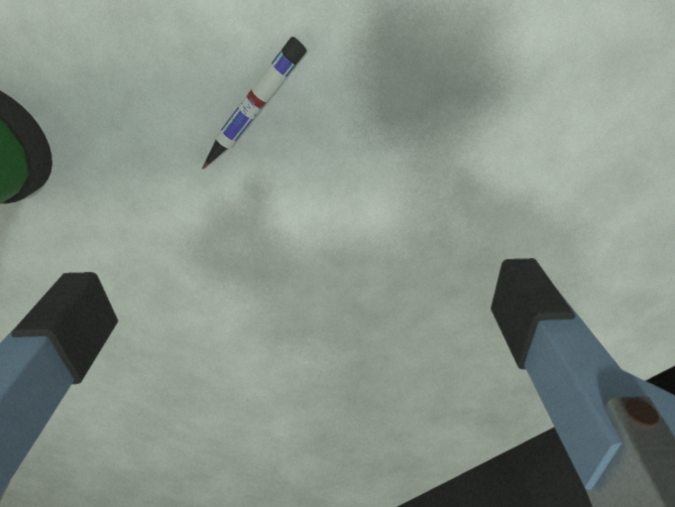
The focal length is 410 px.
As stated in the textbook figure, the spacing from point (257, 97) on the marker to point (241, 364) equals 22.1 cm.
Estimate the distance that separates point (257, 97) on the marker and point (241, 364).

22.1 cm

